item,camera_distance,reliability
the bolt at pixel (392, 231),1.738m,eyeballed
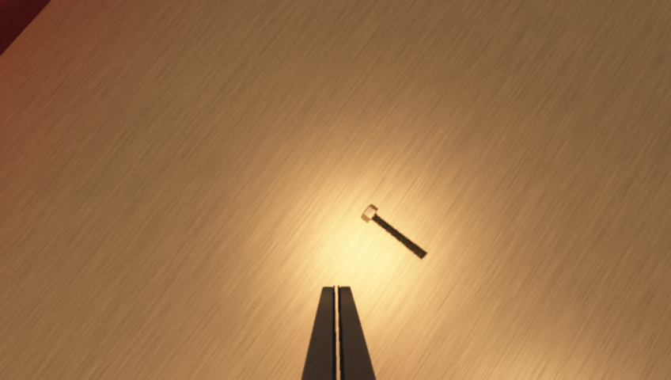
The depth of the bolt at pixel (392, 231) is 0.216m.
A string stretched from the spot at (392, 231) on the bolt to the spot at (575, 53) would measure 0.163m.
